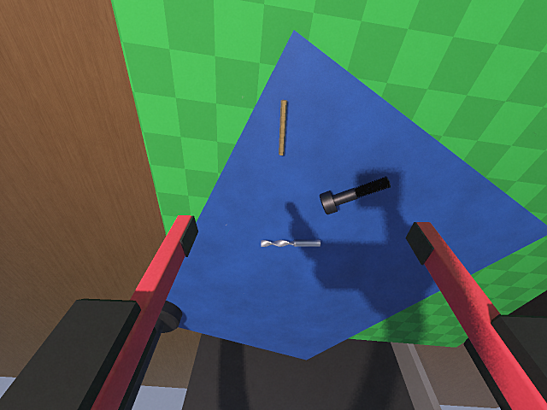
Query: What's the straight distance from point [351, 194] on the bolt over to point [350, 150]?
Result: 4.1 centimeters
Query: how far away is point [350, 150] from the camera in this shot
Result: 20.4 centimeters
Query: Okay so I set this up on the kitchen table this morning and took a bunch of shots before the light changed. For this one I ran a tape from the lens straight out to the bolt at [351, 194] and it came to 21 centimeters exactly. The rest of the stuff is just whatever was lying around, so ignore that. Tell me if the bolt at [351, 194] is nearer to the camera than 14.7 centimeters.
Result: nope
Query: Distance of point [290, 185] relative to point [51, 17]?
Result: 115 centimeters
